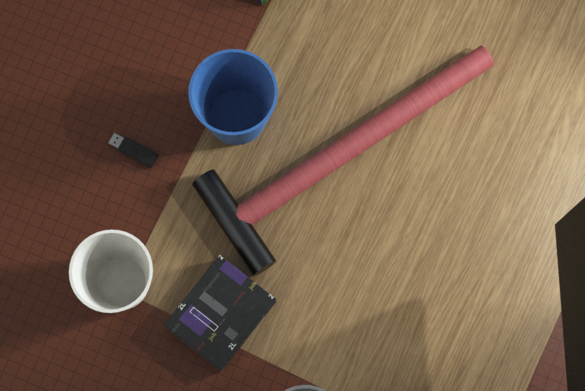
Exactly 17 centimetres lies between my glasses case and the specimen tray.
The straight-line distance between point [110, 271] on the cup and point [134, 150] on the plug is 12 centimetres.
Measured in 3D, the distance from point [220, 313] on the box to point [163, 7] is 33 centimetres.
